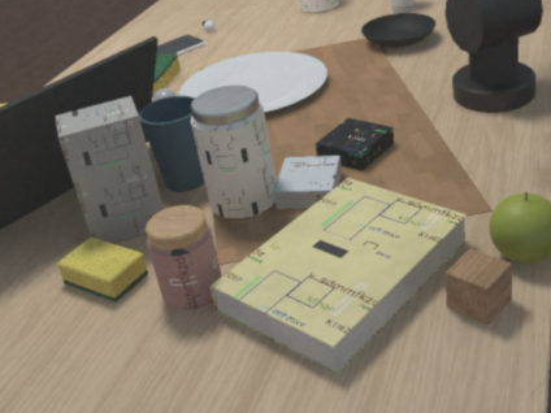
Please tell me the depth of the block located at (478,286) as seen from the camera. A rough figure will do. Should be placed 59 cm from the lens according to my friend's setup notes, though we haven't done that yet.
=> Around 71 cm.
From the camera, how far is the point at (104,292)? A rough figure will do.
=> Around 85 cm.
